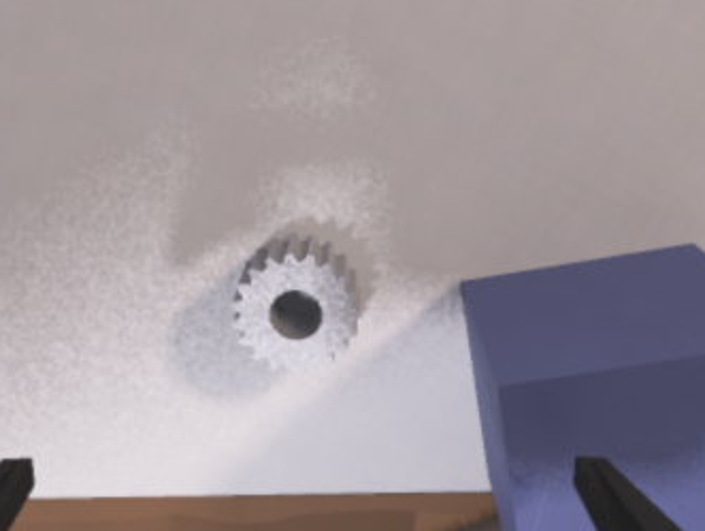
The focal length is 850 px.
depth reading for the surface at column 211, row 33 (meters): 0.173
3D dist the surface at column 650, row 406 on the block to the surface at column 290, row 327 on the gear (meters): 0.076
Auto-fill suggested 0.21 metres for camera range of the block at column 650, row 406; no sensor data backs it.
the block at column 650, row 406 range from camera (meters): 0.144
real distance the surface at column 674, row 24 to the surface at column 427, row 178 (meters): 0.058
